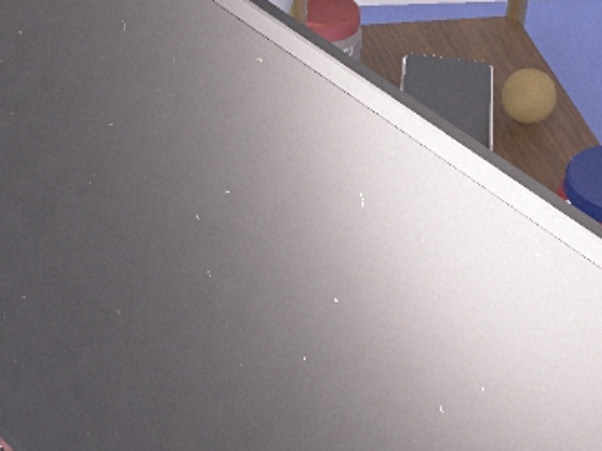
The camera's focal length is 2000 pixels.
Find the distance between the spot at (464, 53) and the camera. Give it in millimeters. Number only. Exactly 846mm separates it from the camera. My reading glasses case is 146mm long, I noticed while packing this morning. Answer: 846
